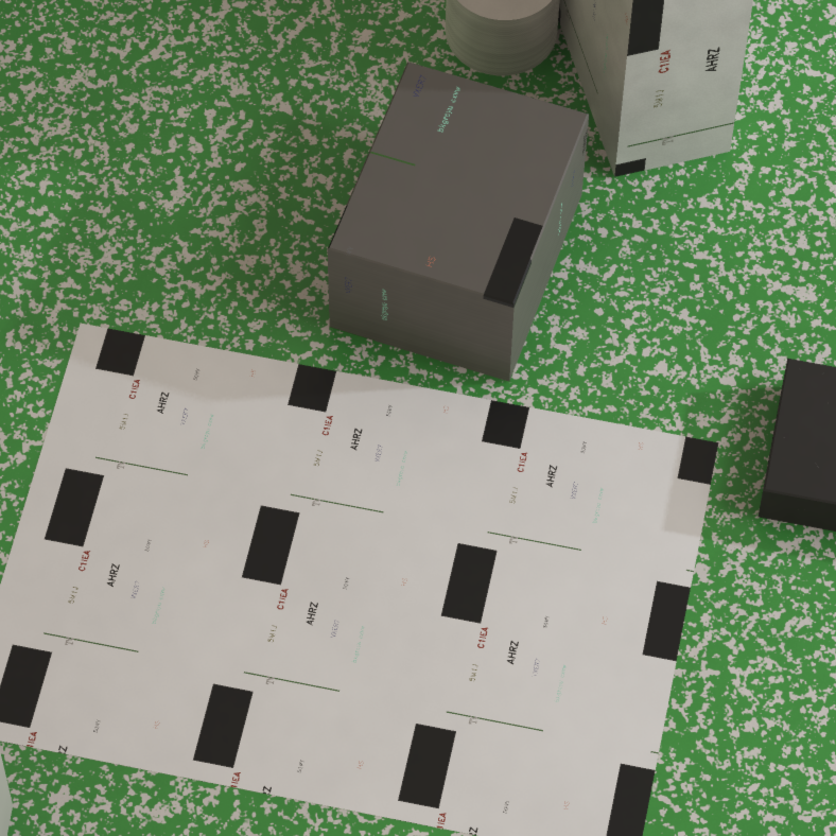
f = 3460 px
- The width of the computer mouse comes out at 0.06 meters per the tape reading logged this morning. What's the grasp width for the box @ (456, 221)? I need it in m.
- The box @ (456, 221): about 0.1 meters.
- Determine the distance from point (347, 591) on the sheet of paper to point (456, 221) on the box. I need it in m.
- They're about 0.17 meters apart.
